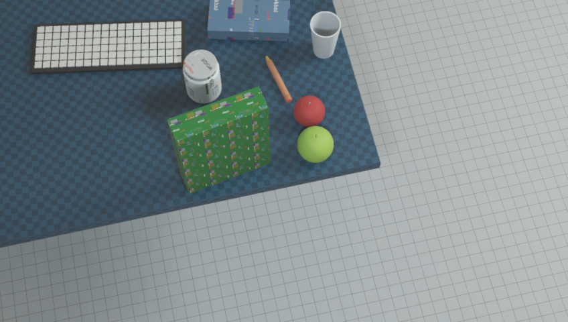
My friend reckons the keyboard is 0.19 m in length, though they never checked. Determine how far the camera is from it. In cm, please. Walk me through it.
Real size: about 35.7 cm
Opposite edges: (32, 49), (184, 43)
Apparent size = sqrt((184 - 32)^2 + (49 - 43)^2) = 152 px
Focal length: about 920 px
Depth = focal length * real size / apparent size = 920 * 35.7 / 152 = 216.1 cm
